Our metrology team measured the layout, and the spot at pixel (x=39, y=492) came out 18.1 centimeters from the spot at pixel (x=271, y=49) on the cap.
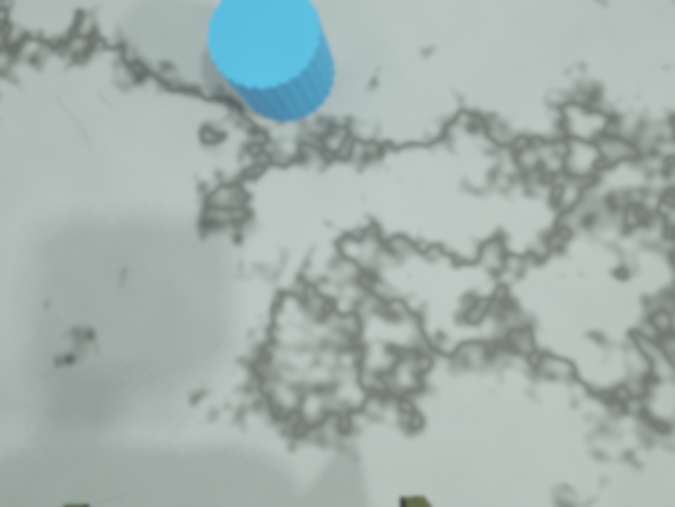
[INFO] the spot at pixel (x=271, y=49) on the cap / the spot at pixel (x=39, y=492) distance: 18.1 centimeters
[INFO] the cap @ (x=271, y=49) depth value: 21.6 centimeters
